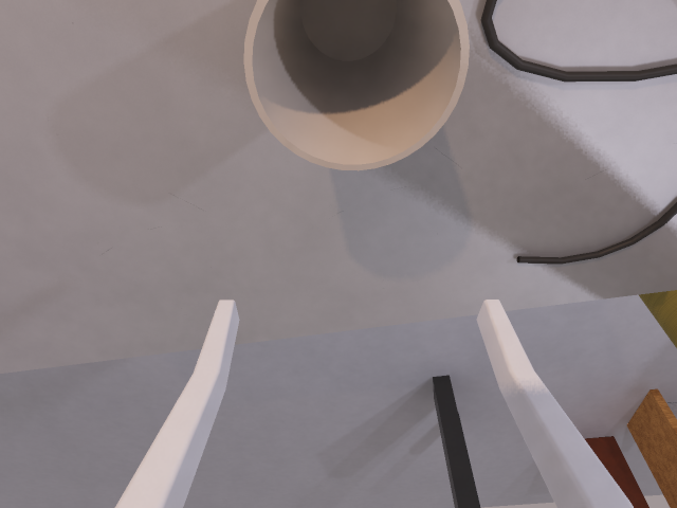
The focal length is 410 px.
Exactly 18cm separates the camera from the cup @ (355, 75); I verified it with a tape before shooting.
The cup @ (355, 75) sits 18cm from the camera.
